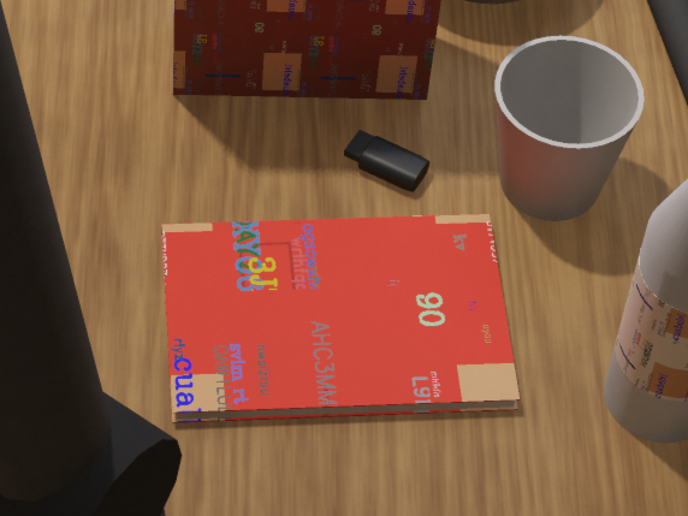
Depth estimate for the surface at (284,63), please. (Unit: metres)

1.37

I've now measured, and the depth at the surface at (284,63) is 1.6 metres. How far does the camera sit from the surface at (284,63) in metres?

1.6

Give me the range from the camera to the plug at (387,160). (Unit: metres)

1.58

